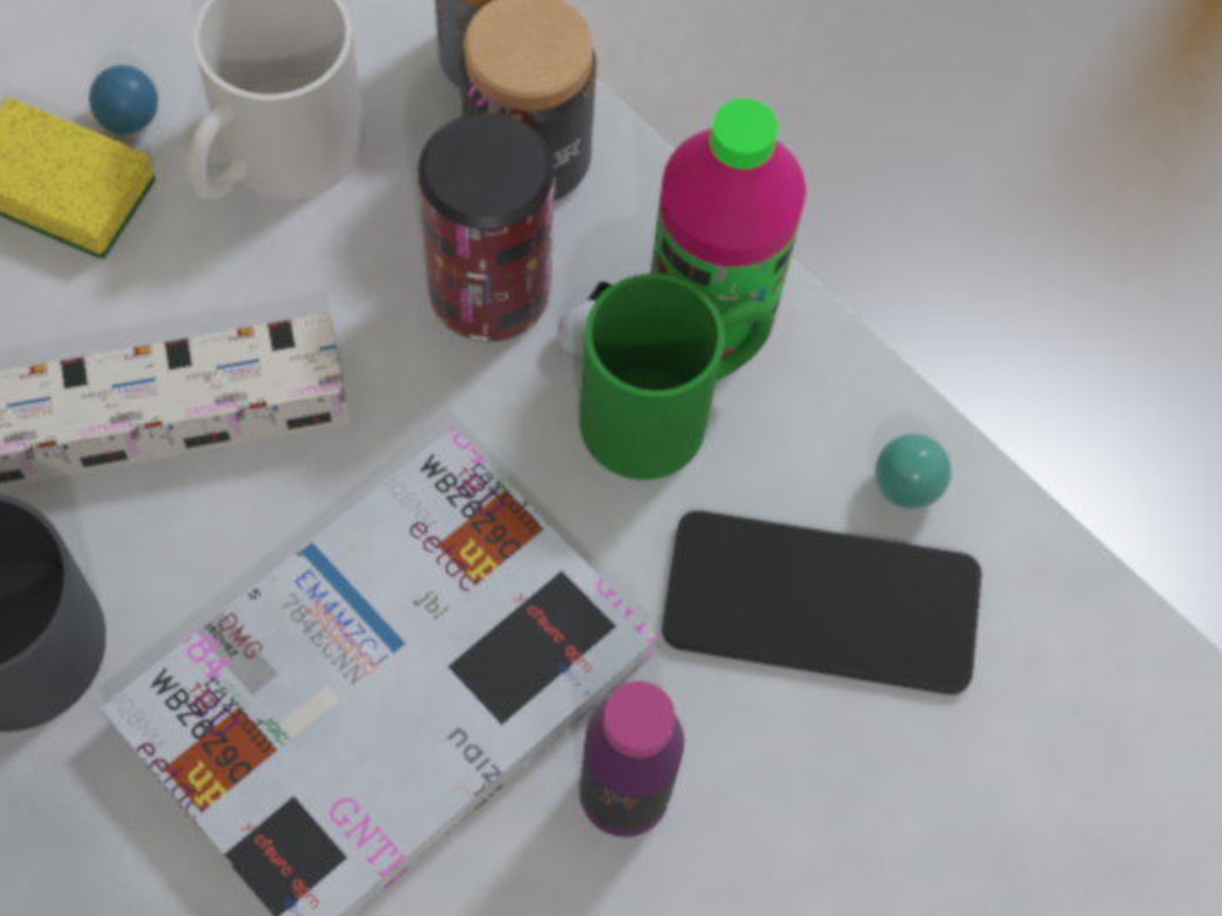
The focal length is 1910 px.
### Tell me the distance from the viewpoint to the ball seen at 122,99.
The ball seen at 122,99 is at a depth of 1.037 m.

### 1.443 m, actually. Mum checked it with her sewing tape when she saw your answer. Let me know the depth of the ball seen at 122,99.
The distance from the camera to the ball seen at 122,99 is 1.443 m.

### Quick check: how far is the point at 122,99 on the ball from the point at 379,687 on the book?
A string stretched from the point at 122,99 on the ball to the point at 379,687 on the book would measure 0.504 m.

